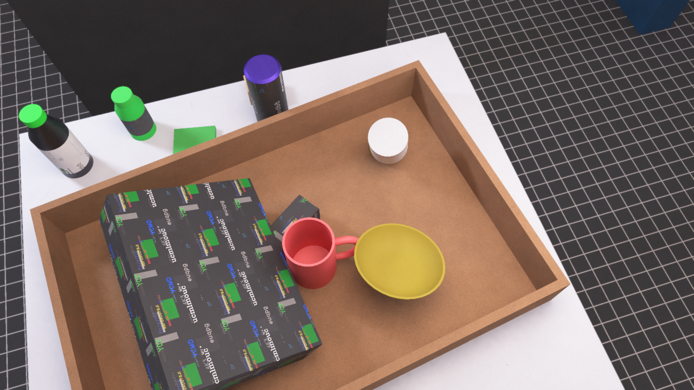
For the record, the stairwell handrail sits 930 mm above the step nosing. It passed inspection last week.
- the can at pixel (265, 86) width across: 51 mm
